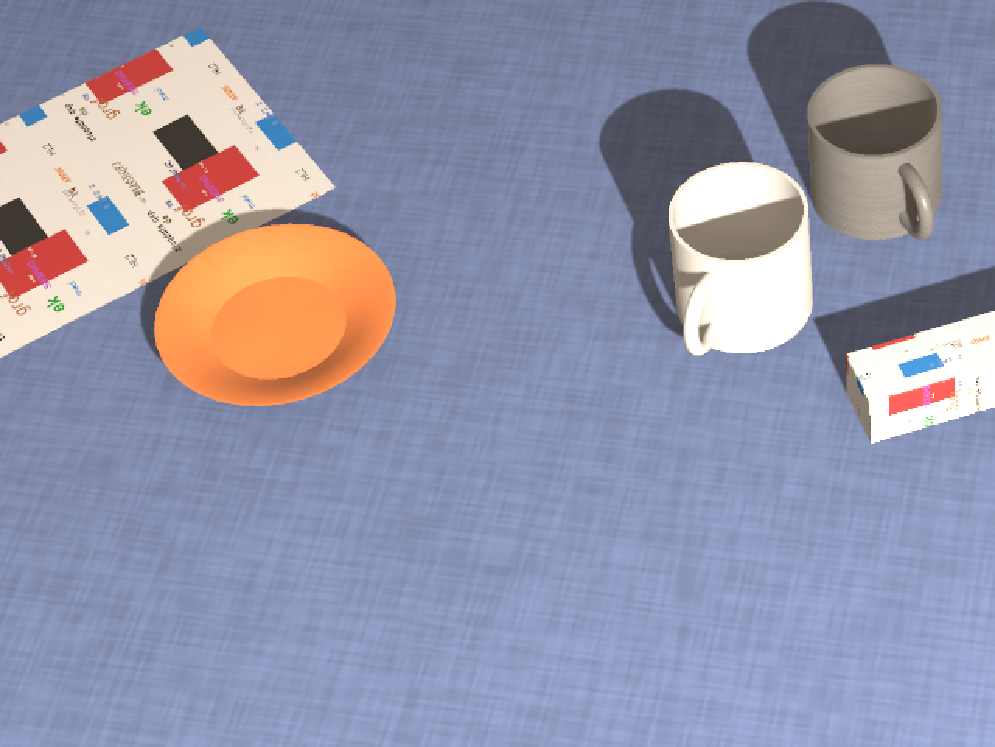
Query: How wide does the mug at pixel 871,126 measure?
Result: ~0.09 m
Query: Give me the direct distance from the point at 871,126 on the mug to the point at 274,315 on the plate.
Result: ~0.43 m
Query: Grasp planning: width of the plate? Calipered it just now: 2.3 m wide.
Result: That 2.3 m doesn't fit this picture. I'd estimate 0.16 m.
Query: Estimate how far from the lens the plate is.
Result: ~1.98 m
